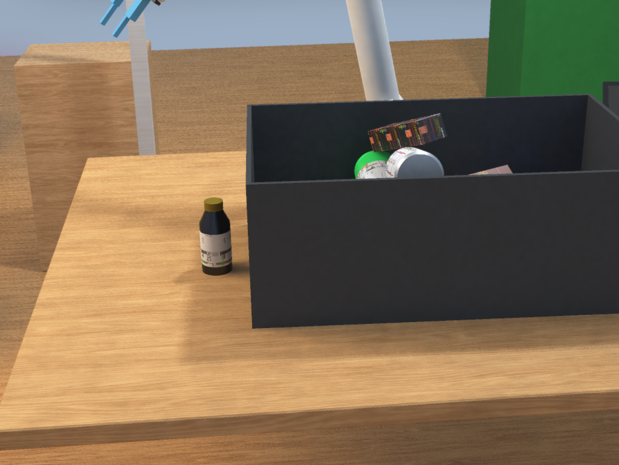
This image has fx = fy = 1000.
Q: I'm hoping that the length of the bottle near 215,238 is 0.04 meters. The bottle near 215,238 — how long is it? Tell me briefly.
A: Approximately 0.13 meters.
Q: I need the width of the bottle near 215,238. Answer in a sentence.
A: I'd put it at 0.05 meters.
